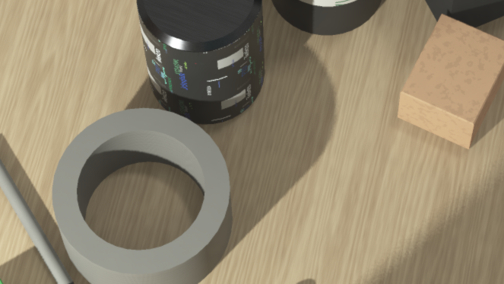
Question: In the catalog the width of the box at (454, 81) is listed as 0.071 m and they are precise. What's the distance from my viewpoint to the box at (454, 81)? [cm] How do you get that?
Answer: Real span = 7.1 cm, as given
Edge pixels: (416, 62), (493, 99)
Apparent span = √((493 - 416)² + (99 - 62)²) = 85 px
Focal length ≈ 1790 px
Depth = focal length × real span / apparent span = 1790 × 7.1 / 85 = 149.5 cm
